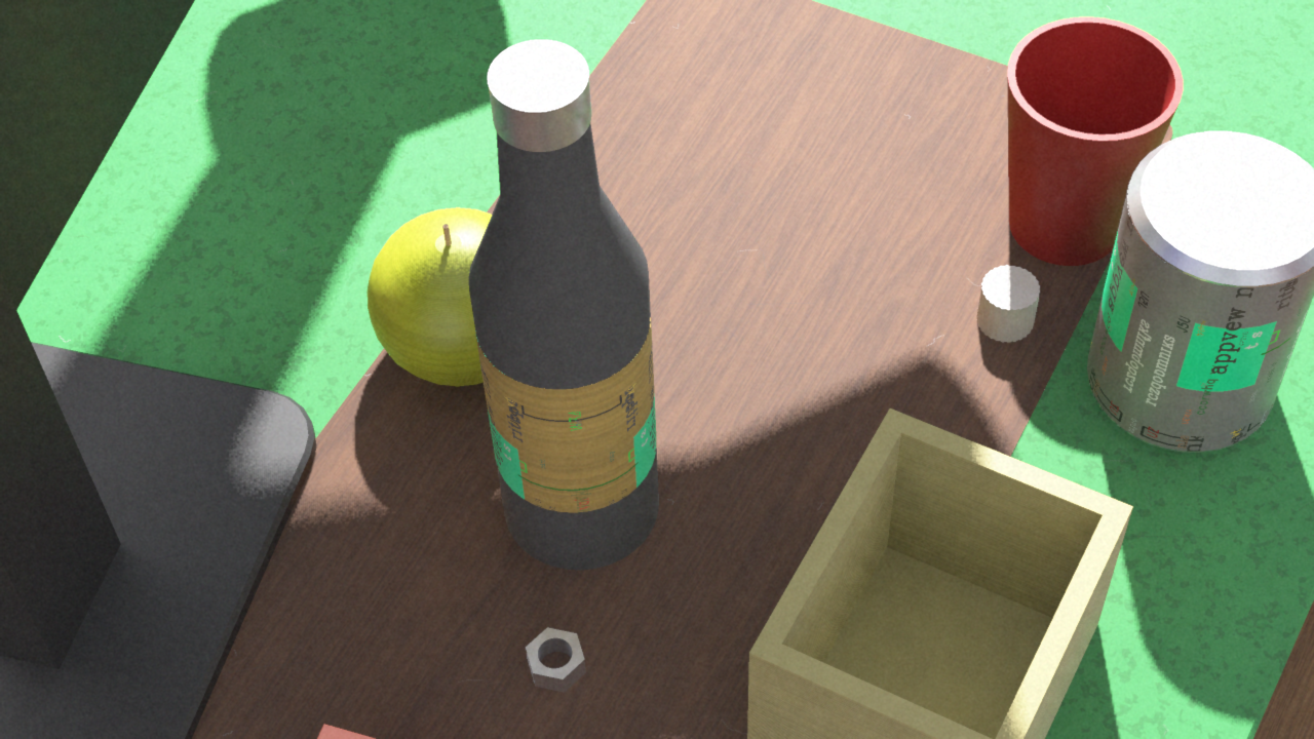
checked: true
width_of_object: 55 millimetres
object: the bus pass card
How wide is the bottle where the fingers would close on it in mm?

58

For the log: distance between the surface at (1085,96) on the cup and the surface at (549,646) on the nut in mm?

320

